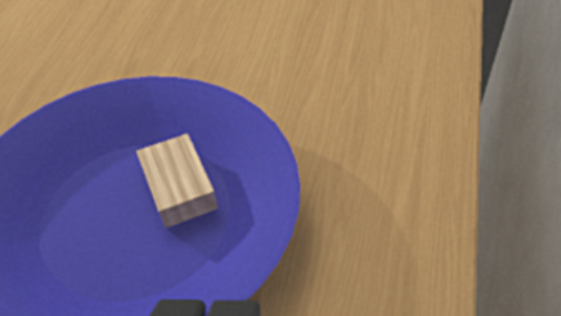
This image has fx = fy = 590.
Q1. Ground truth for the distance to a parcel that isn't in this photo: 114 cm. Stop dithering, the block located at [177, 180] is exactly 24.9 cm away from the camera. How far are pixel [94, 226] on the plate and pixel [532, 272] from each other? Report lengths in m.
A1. Approximately 0.252 m.

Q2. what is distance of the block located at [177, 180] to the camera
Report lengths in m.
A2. 0.249 m.

